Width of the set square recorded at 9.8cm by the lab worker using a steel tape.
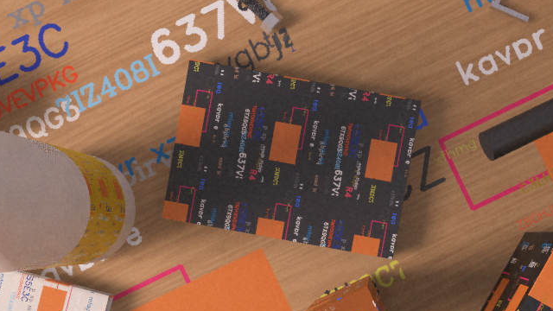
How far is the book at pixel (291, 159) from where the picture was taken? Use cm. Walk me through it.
Physical size ≈ 12.6 cm
Opposite edges: (277, 237), (305, 79)
Size in pixels = √((305 − 277)² + (237 − 79)²) = 160 px
Focal length ≈ 1220 px
Depth = focal length × physical size ÷ size in pixels = 1220 × 12.6 ÷ 160 = 96.1 cm
